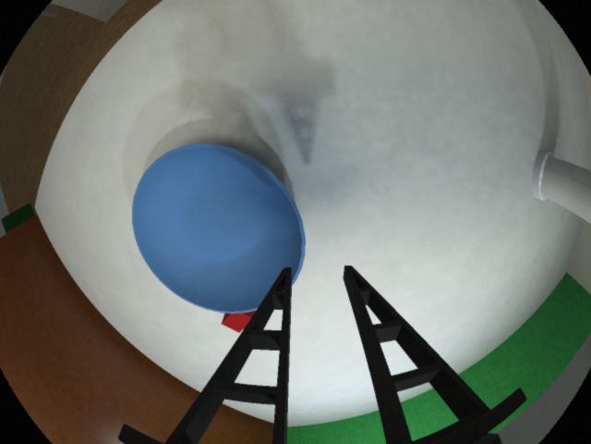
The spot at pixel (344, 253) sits 21cm from the camera.
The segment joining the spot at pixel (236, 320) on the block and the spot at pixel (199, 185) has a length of 17cm.
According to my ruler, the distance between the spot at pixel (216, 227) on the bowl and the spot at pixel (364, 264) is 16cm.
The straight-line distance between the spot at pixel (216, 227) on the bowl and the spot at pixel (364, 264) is 16cm.
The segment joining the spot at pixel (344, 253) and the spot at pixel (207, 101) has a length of 20cm.
